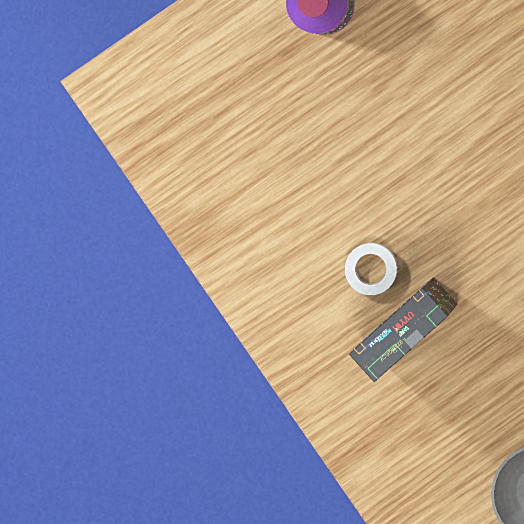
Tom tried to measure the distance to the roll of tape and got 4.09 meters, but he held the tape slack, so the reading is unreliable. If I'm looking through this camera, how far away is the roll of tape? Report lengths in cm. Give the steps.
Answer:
Actual size: about 5.3 cm
Edges: (345, 269), (397, 269)
Size in the image = 397 - 345 = 52 px
Focal length: about 3510 px
Depth = focal length * actual size / size in the image = 3510 * 5.3 / 52 = 357.8 cm
